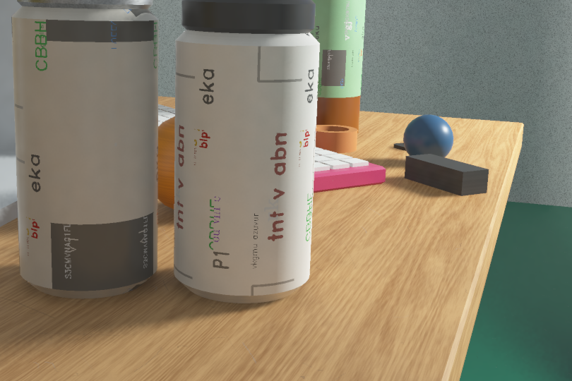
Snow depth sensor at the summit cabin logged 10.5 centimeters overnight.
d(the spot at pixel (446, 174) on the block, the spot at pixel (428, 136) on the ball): 8.7 centimeters
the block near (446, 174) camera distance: 63.5 centimeters
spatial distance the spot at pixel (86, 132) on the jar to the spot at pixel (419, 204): 29.4 centimeters
